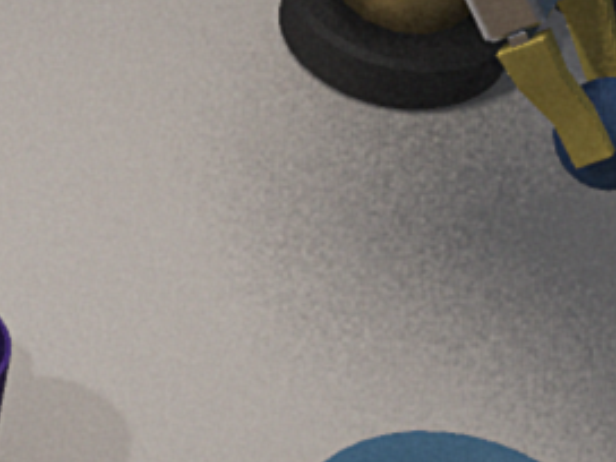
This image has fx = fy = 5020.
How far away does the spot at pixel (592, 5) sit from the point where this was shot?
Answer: about 2.52 meters
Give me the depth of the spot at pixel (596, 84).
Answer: about 2.48 meters
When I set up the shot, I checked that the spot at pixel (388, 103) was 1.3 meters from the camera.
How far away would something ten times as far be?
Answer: 13 meters
